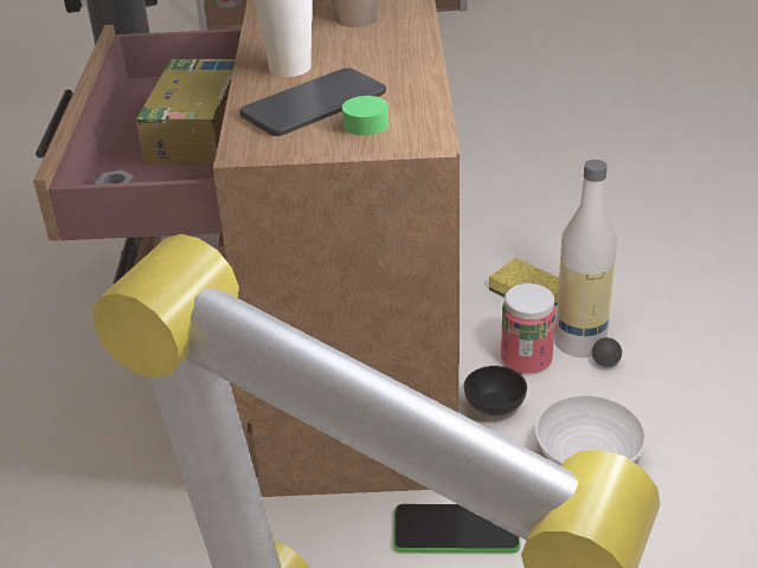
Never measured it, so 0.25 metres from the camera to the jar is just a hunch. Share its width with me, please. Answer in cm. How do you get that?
Depth ≈ 153.7 cm
Endpoints: (502, 327), (553, 330)
Apparent span = √((553 - 502)² + (330 - 327)²) = 51 px
Focal length ≈ 1100 px
Physical span = depth · apparent span / focal length = 153.7 · 51 / 1100 = 7.1 cm
